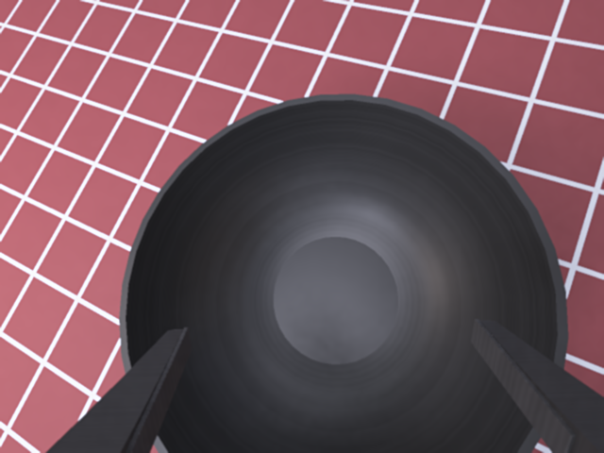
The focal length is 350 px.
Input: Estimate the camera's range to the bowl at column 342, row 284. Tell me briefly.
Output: About 18.4 centimeters from the camera.
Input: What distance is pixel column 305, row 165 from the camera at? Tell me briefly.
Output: Estimated at 18 centimeters.
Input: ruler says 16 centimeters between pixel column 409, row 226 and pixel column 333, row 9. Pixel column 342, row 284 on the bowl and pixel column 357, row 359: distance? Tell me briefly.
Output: 3.7 centimeters
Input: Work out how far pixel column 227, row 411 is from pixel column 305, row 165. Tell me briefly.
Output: It comes to 12 centimeters.
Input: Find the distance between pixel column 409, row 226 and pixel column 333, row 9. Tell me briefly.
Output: It's 16 centimeters.
